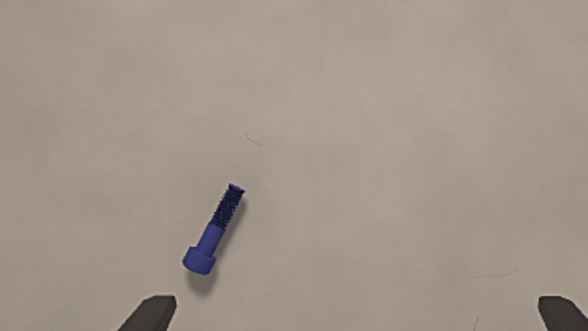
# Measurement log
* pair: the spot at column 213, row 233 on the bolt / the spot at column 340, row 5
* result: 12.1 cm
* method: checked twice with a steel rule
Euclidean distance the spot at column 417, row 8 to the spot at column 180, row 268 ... 16.5 cm
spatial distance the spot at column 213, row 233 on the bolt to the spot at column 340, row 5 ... 12.1 cm
